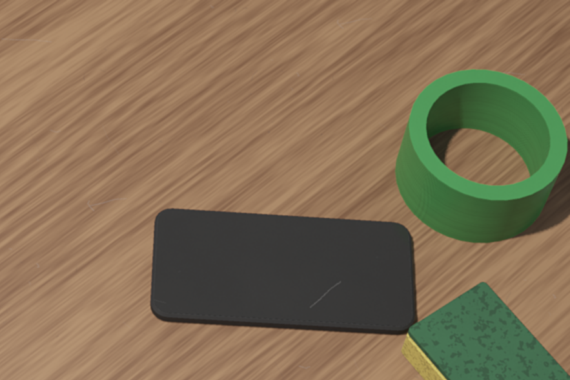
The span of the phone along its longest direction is 15.5 centimeters.
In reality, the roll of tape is 9.3 centimeters wide.
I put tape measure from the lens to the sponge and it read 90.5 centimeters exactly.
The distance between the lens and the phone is 95.1 centimeters.
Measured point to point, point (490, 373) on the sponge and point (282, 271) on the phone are 13.7 centimeters apart.
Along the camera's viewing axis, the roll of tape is 101.3 centimeters out.
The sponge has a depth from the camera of 90.5 centimeters.
